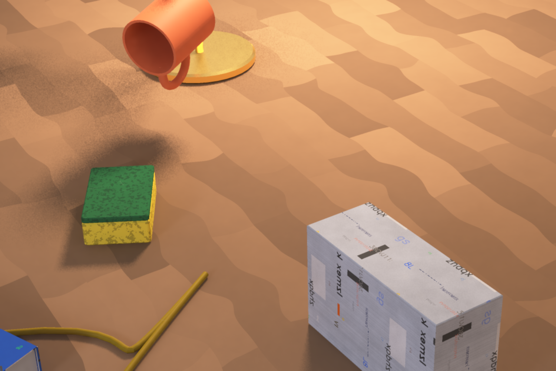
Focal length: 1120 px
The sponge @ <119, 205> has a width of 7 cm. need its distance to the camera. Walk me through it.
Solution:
Physical size ≈ 7.0 cm (as stated)
Endpoints: (83, 206), (155, 203)
Size in pixels = √((155 - 83)² + (206 - 203)²) = 72 px
Depth = focal length · physical size / size in pixels = 1120 · 7.0 / 72 = 108.9 cm
